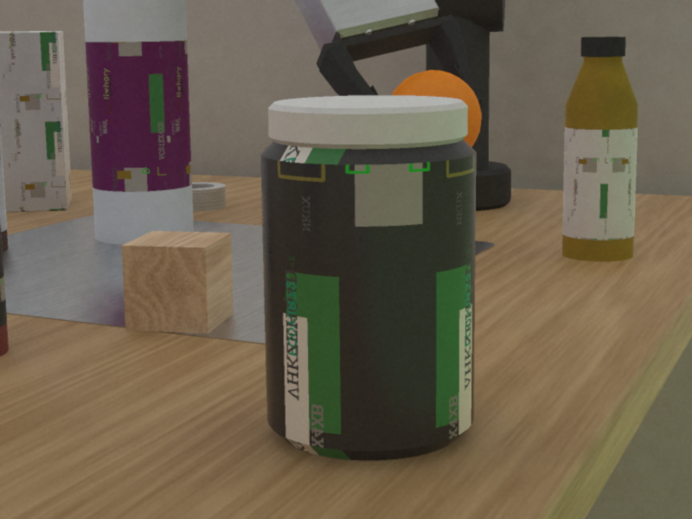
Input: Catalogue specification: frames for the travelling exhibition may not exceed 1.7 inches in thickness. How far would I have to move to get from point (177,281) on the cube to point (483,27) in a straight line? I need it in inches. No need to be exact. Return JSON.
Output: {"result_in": 20}
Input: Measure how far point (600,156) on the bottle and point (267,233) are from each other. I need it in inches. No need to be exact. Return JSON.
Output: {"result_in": 16}
